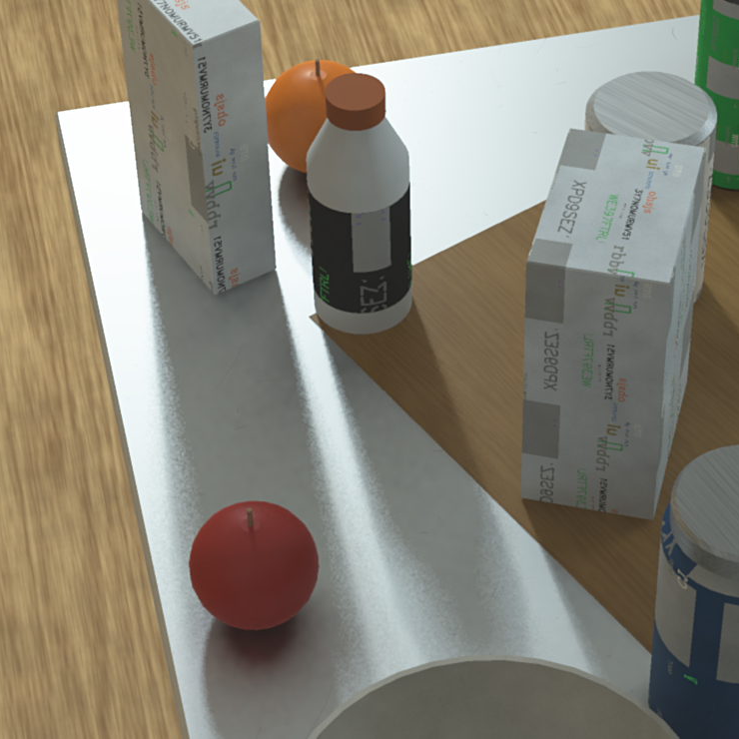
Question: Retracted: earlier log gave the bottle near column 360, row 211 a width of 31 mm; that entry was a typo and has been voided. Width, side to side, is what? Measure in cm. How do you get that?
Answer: Distance from the camera ~ 131.2 cm
Edges: (309, 205), (410, 201)
Apparent span = sqrt((410 - 309)**2 + (205 - 201)**2) = 101 px
Focal length ~ 2590 px
Physical span = distance from the camera * apparent span / focal length = 131.2 * 101 / 2590 = 5.1 cm
